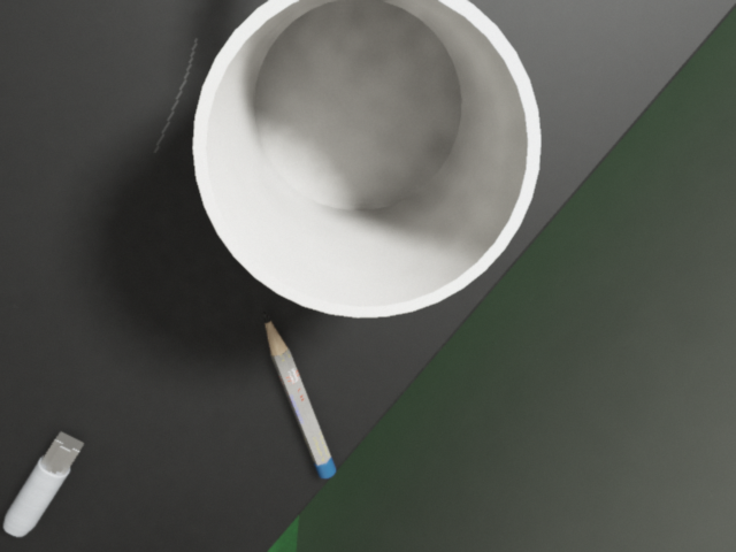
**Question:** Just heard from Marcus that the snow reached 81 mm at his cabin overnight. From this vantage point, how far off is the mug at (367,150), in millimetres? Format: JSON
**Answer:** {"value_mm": 261}

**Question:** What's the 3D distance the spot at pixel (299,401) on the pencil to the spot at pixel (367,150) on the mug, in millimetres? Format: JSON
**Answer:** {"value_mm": 113}

